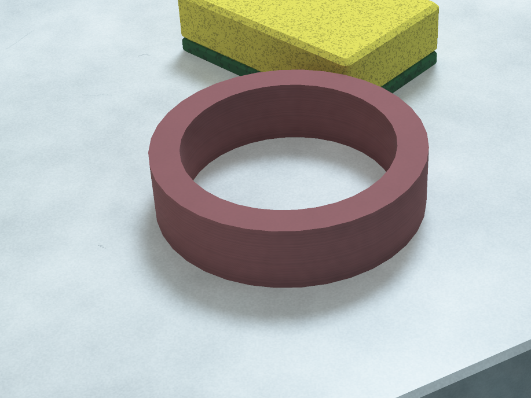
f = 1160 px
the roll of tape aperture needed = 9.3 cm
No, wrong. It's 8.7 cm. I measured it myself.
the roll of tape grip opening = 8.7 cm
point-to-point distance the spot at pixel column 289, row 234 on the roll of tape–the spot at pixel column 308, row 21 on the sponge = 11.8 cm
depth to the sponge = 43.2 cm
